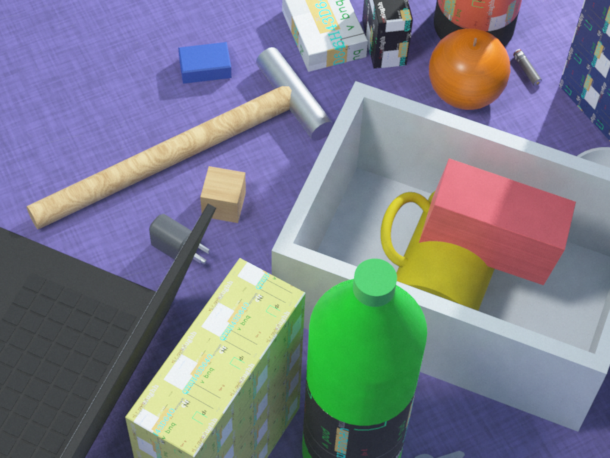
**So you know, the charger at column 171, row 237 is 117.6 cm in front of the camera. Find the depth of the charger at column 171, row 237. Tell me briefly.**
Depth: 117.6 cm.

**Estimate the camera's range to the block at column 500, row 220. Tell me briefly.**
109.3 cm from the camera.

